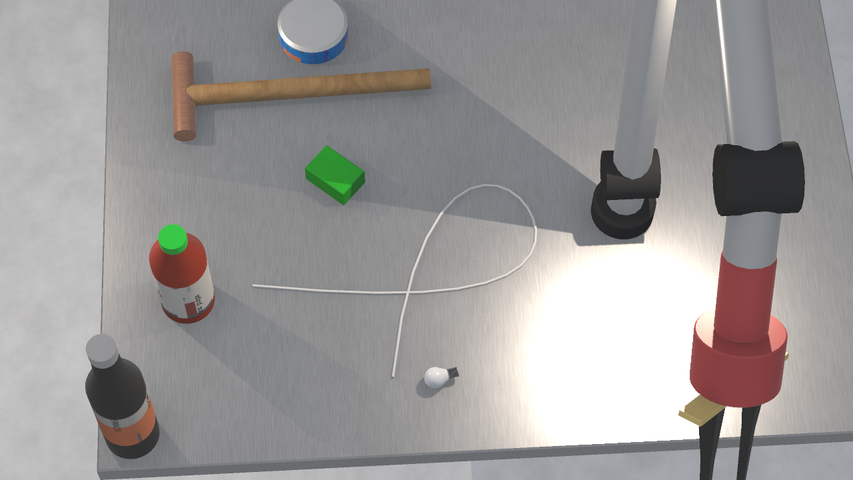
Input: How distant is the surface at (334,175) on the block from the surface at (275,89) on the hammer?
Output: I'd say 0.5 feet.
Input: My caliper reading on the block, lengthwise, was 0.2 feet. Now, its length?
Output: 0.2 feet.
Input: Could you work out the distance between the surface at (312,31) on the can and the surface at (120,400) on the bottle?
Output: 1.8 feet
